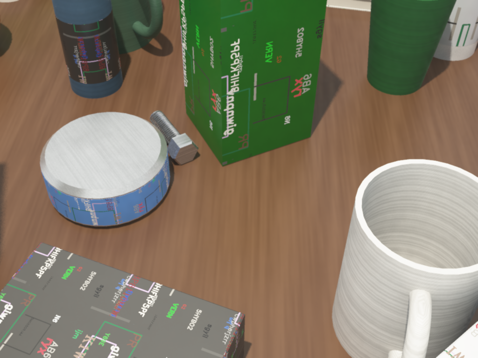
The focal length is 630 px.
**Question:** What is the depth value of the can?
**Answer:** I'd estimate 408 mm.

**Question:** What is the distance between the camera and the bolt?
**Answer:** The depth is 454 mm.

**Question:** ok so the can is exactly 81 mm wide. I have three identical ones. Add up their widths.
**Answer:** Going by the figure you gave, it's 243 mm.

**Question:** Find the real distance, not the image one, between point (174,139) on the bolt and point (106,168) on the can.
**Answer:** Straight line: 64 mm.

